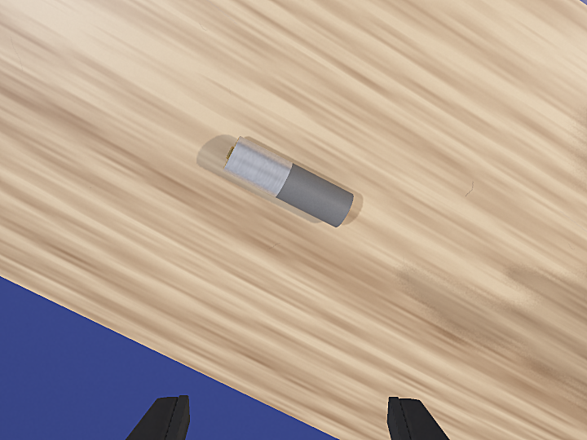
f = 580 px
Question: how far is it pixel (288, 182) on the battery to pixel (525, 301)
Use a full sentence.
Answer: In the real scene, pixel (288, 182) on the battery and pixel (525, 301) are separated by 167 millimetres, point to point.

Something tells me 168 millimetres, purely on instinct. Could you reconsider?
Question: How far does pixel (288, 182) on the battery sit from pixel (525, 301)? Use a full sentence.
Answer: From pixel (288, 182) on the battery to pixel (525, 301) it is 167 millimetres.

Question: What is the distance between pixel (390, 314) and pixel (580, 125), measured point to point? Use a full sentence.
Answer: Pixel (390, 314) and pixel (580, 125) are 152 millimetres apart.

